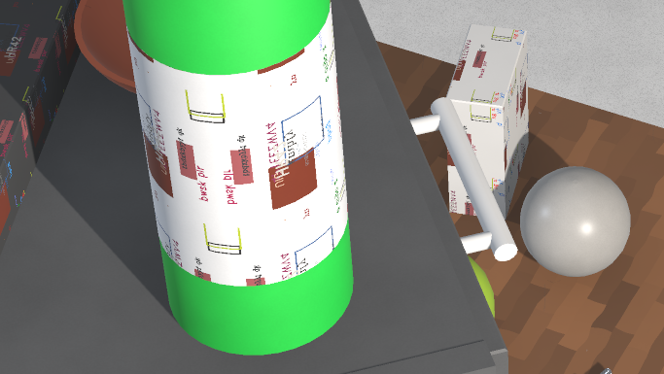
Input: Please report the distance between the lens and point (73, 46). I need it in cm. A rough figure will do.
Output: About 117 cm.
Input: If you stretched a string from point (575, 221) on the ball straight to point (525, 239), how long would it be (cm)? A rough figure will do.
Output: 4 cm or so.
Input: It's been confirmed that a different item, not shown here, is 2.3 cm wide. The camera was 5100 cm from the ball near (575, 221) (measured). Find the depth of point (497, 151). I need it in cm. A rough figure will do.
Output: It's 158 cm away.
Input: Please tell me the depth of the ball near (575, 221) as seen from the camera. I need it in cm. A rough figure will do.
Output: I think there's been a mix-up: it looks like 154 cm, not 5100 cm.
